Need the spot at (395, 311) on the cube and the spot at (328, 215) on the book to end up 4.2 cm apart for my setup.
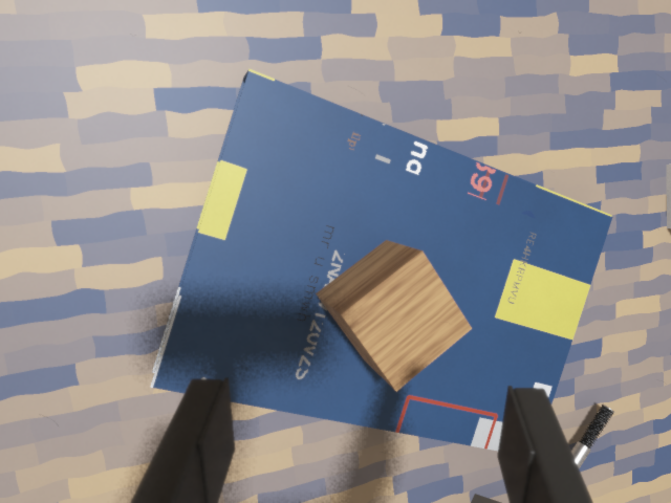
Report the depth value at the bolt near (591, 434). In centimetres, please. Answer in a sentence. Seen from the camera, the bolt near (591, 434) lies at a depth of 29 cm.
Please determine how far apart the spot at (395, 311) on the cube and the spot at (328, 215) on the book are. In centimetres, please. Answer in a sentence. As the crow flies, the spot at (395, 311) on the cube to the spot at (328, 215) on the book is 5.2 cm.
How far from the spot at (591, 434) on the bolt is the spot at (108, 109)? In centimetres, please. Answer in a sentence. The spot at (591, 434) on the bolt and the spot at (108, 109) are 27.8 cm apart.
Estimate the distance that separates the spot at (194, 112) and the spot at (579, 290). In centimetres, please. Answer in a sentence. In the real scene, the spot at (194, 112) and the spot at (579, 290) are separated by 19.5 cm, point to point.
